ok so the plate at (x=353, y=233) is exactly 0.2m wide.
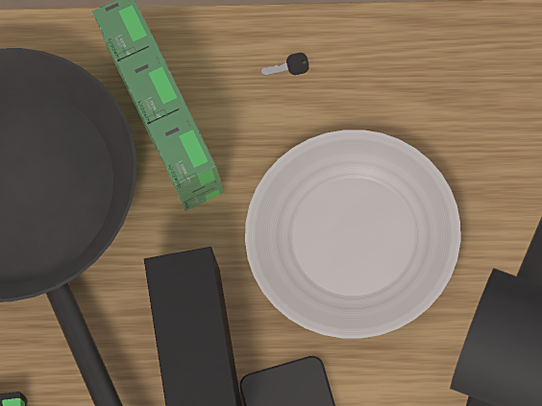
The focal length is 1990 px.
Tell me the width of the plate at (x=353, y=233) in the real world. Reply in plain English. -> The span of the plate at (x=353, y=233) from edge to edge is 0.2m.
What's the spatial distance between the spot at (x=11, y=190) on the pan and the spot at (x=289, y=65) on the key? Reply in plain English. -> Measured in 3D, the distance from the spot at (x=11, y=190) on the pan to the spot at (x=289, y=65) on the key is 0.29m.
